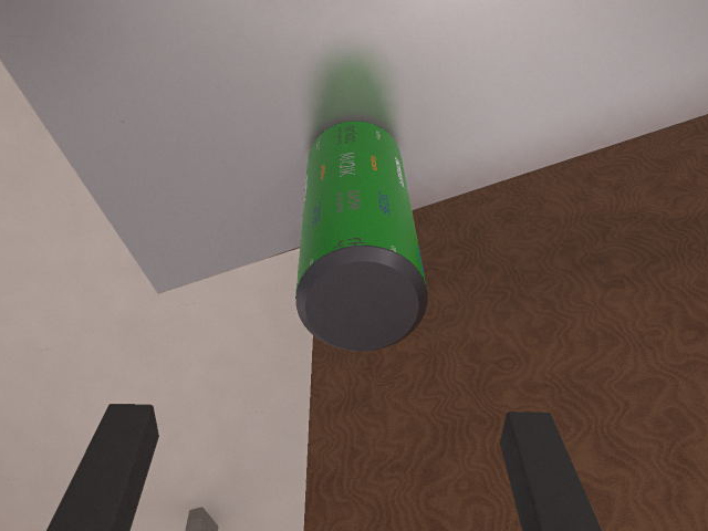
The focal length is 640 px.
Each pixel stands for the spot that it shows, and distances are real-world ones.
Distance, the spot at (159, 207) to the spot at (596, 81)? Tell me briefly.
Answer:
roughly 25.4 cm
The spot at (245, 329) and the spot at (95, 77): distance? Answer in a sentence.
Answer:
That's roughly 109.7 cm.
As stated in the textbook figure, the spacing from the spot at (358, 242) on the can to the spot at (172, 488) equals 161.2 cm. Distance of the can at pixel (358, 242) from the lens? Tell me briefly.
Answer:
Depth: 23.9 cm.
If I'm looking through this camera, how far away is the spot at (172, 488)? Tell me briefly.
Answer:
166.3 cm from the camera.
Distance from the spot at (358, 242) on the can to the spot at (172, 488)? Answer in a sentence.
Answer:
The stated value is 161.2 cm.
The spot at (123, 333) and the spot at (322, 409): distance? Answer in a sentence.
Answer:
I get 84.6 cm.
